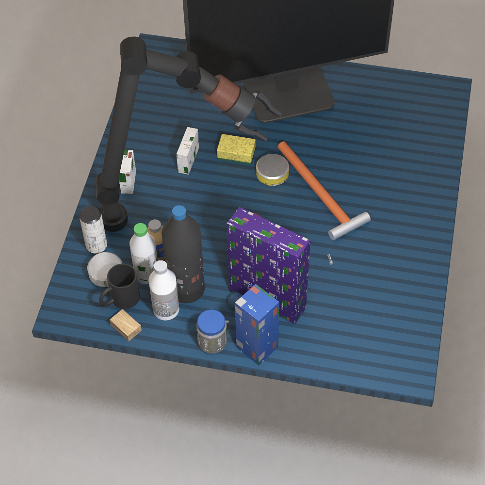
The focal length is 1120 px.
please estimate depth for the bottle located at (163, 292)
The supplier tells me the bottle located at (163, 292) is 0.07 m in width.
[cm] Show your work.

Physical size = 7.0 cm, as given
Endpoints: (150, 291), (176, 288)
Size in the image = √((176 - 150)² + (291 - 288)²) = 26 px
Depth = focal length · physical size / size in the image = 1120 · 7.0 / 26 = 301.5 cm
